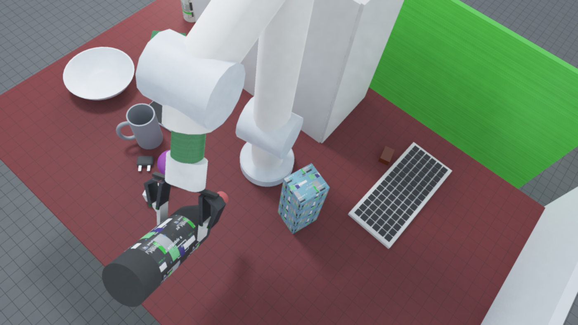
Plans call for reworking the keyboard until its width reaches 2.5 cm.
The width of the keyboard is 12.9 cm.
